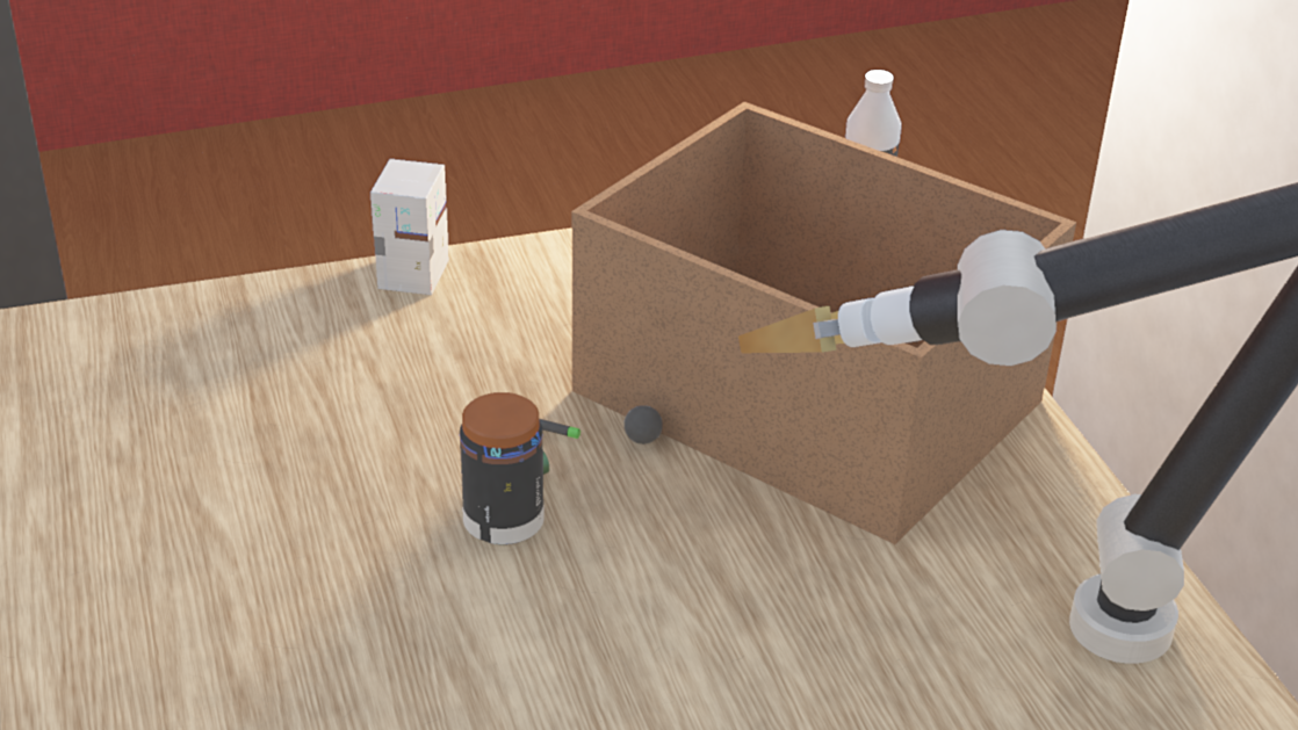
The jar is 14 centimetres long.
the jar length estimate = 14 centimetres
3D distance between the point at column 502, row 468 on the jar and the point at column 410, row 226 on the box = 44 centimetres
